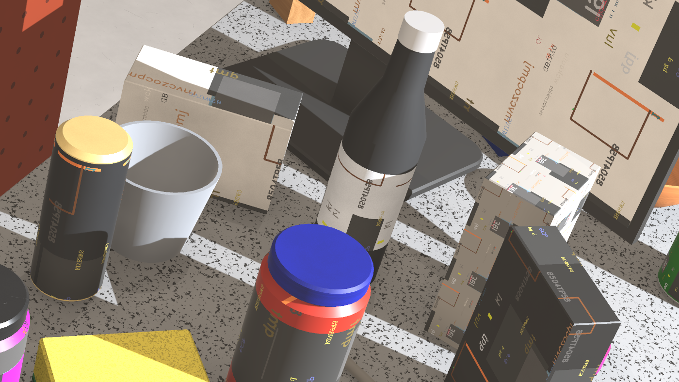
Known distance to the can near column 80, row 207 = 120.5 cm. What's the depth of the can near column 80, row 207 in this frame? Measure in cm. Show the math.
Distance from the camera ~ 120.5 cm (given)
There's nothing to calculate: the depth is 120.5 cm.
